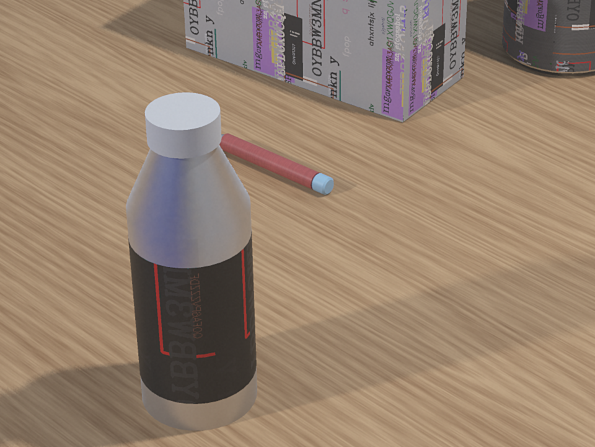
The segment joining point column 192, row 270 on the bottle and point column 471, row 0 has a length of 453 mm.
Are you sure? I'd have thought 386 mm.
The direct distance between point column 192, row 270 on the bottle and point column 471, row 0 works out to 453 mm.
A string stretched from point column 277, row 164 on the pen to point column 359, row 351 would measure 158 mm.
